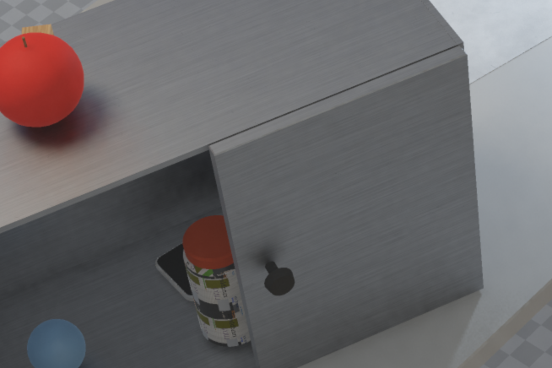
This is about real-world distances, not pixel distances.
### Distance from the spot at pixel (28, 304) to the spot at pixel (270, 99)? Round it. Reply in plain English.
It's about 0.4 meters.

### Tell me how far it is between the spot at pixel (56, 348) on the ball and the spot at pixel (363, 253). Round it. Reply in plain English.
About 0.3 meters apart.

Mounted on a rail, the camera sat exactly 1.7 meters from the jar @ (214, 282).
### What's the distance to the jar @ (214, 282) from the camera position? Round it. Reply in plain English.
That's given as 1.7 meters.

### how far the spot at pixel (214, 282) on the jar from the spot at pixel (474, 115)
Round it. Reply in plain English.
I get 0.4 meters.

